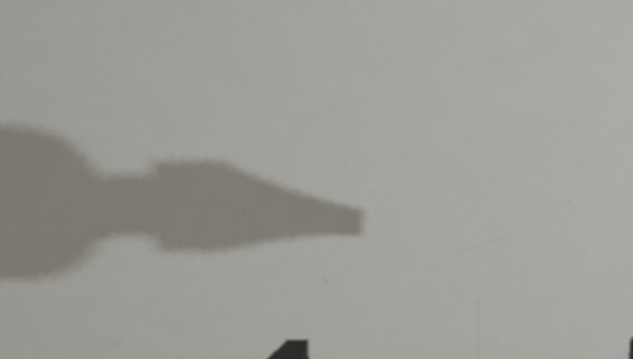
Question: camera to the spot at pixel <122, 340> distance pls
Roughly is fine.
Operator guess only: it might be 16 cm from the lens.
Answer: The depth is 19 cm.

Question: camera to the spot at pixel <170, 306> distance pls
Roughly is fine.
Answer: It's roughly 18 cm from the lens.

